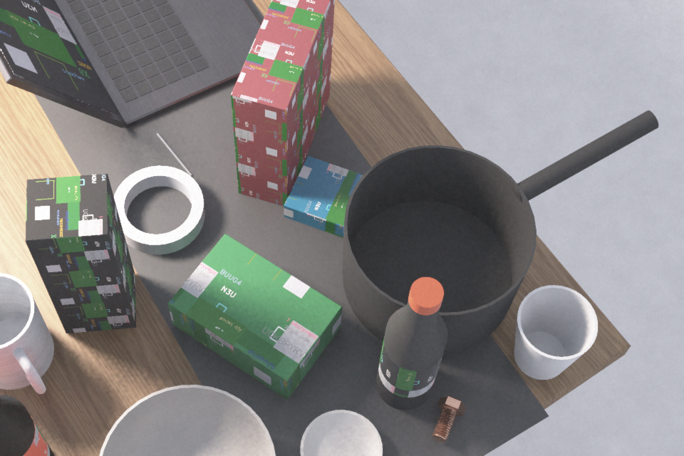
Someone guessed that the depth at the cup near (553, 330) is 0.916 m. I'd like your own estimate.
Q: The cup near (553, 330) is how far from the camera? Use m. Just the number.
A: 1.24
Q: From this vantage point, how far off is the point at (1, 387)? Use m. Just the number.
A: 1.19
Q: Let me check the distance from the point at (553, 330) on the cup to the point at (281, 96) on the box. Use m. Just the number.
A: 0.392
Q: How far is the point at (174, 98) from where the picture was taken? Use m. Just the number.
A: 1.363
